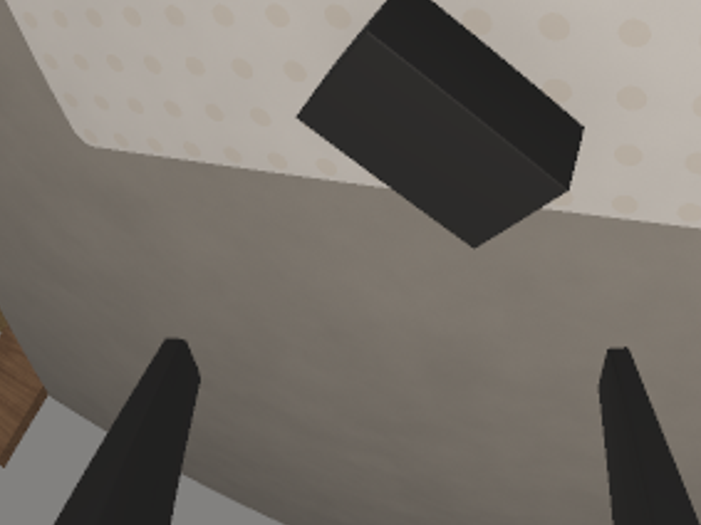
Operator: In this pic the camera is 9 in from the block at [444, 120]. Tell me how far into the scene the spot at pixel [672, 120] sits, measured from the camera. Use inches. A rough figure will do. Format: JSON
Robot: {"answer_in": 9}
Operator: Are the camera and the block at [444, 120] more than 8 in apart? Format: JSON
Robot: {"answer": true}
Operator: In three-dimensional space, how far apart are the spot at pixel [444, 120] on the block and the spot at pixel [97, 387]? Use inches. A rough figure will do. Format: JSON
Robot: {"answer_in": 34}
